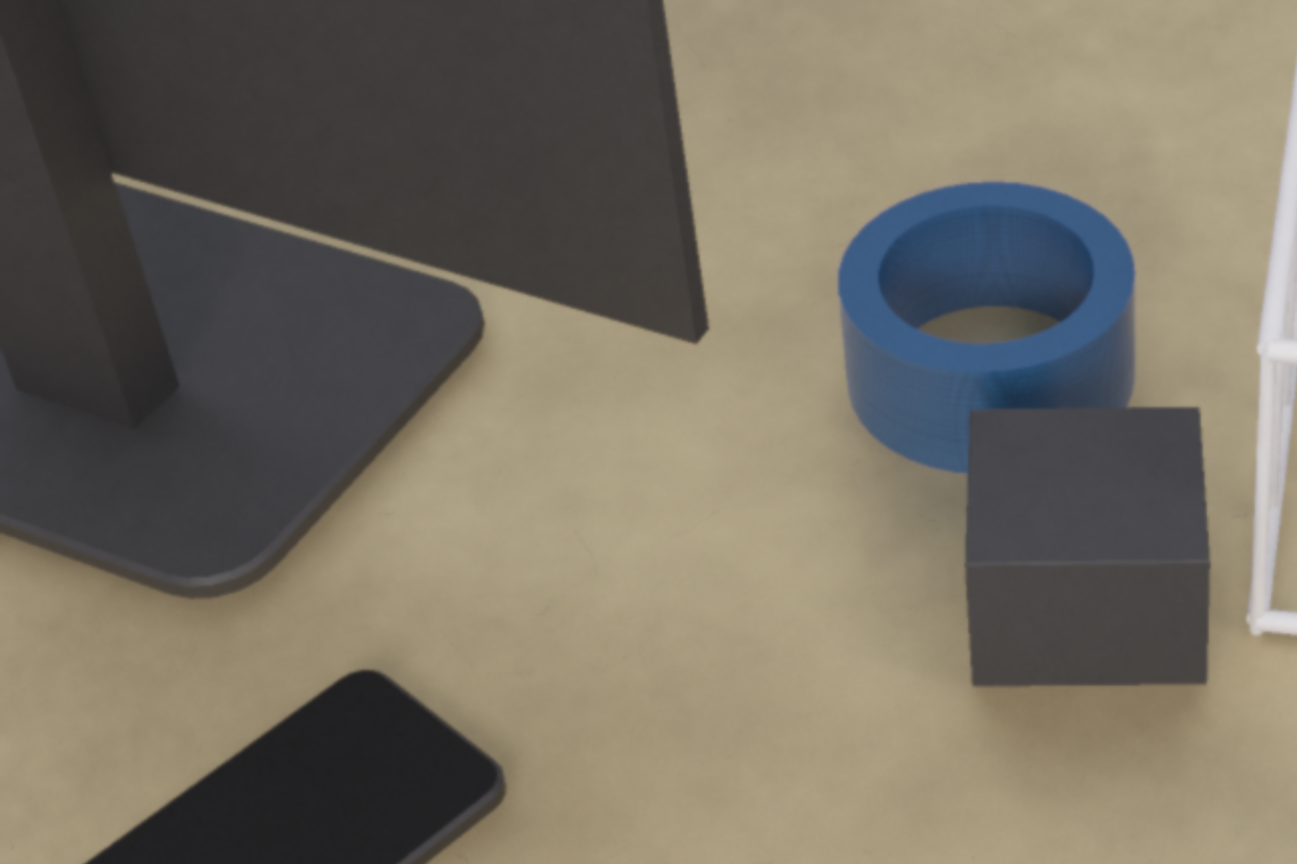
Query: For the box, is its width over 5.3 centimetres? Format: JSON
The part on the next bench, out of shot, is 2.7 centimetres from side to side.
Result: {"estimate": true}
